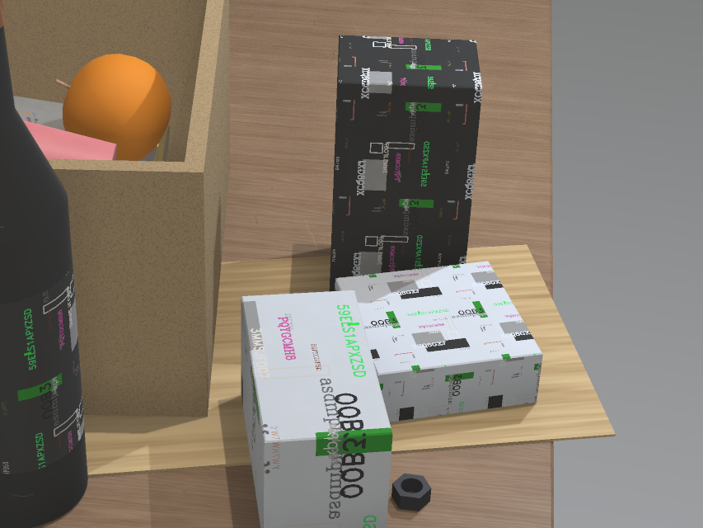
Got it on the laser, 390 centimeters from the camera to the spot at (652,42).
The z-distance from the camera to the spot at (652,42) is 390 centimeters.
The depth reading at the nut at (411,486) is 108 centimeters.
